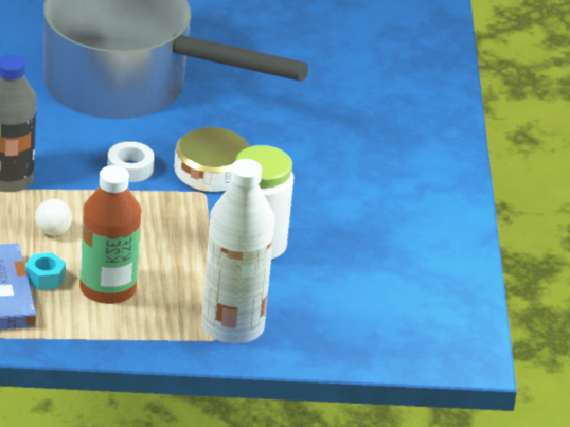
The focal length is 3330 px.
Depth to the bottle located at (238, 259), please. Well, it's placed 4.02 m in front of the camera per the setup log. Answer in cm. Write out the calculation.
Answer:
Distance from the camera = 402.0 cm (your figure)
There's nothing to calculate: the depth is 402.0 cm.
